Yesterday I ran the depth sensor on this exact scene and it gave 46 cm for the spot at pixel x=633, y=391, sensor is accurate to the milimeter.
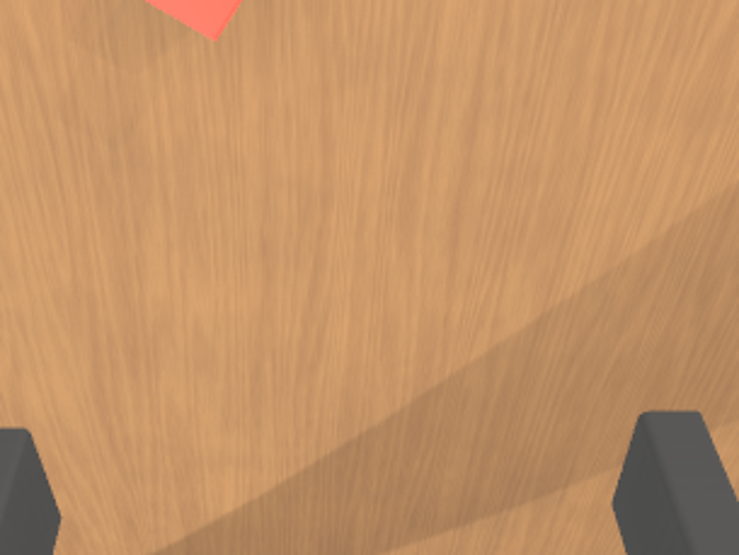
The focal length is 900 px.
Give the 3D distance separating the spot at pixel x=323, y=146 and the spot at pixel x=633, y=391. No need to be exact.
Taking depth into account, the spot at pixel x=323, y=146 and the spot at pixel x=633, y=391 are 21 cm apart.

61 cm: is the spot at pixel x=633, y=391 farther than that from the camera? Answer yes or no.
No

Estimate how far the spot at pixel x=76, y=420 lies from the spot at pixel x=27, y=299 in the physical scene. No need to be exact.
Going straight from the spot at pixel x=27, y=299 to the spot at pixel x=76, y=420 covers 9 cm.

